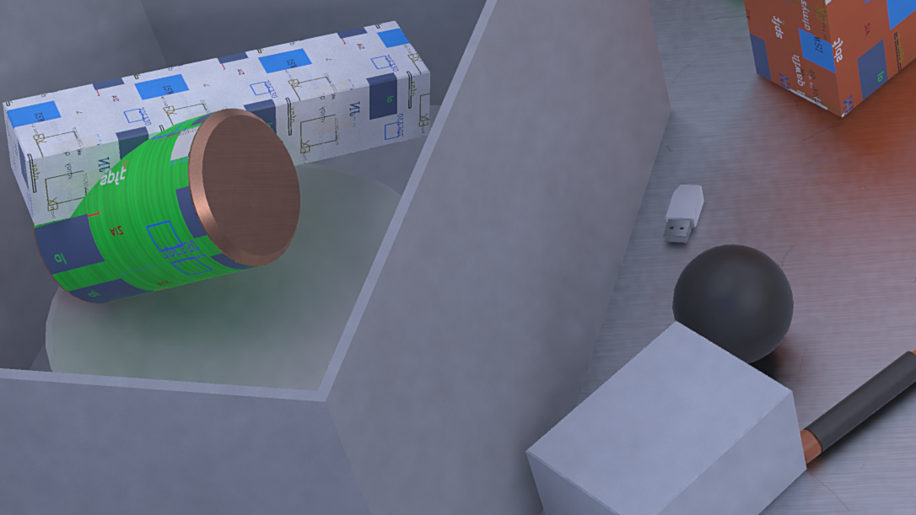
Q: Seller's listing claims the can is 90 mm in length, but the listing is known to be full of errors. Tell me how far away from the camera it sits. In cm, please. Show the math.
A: Real size: about 12.7 cm
Opposite edges: (34, 239), (296, 174)
Size in pixels = sqrt((296 - 34)^2 + (239 - 174)^2) = 270 px
Focal length: about 2150 px
Depth = focal length * real size / size in pixels = 2150 * 12.7 / 270 = 101.1 cm
